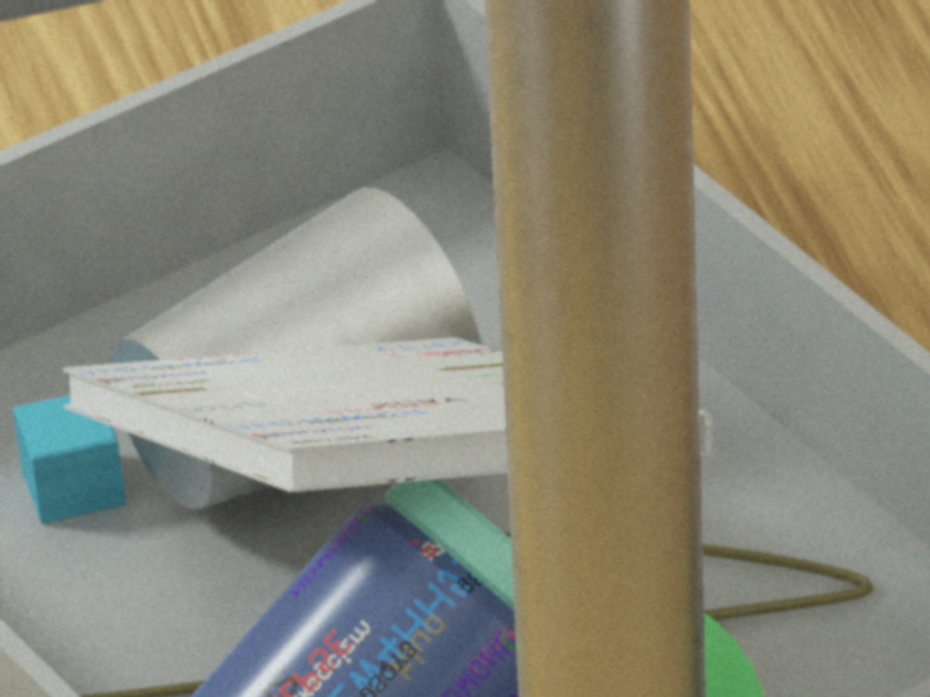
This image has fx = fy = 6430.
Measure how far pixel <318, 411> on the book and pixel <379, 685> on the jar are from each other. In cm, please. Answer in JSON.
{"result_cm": 9}
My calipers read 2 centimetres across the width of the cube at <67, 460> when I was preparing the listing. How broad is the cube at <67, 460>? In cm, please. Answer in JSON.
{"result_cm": 2}
